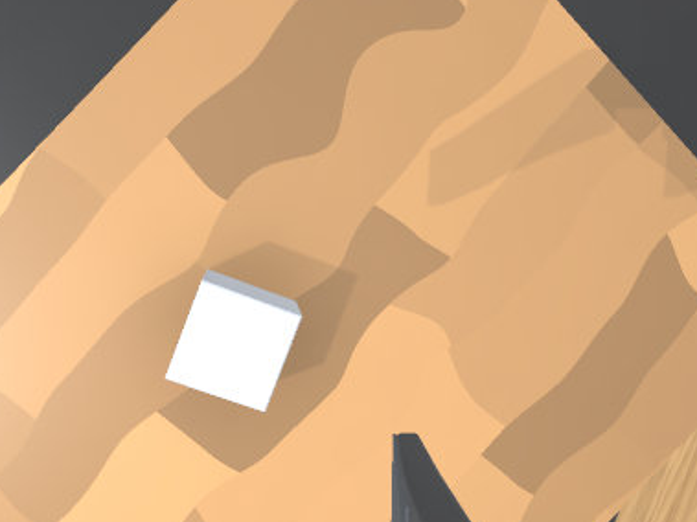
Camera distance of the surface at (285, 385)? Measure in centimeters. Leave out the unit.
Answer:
32.8
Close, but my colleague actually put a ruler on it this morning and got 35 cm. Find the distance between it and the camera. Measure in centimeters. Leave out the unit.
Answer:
35
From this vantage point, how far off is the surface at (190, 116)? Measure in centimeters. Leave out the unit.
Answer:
33.3
